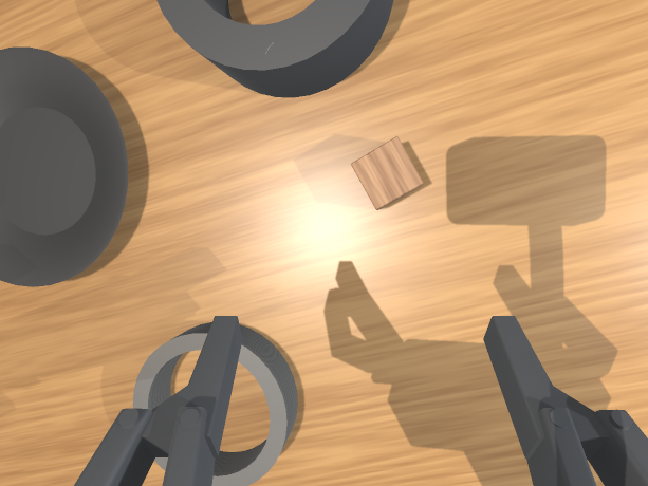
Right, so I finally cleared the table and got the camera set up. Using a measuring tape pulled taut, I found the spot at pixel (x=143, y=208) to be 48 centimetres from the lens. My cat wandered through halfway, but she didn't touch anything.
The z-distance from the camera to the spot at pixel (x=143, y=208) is 48 centimetres.
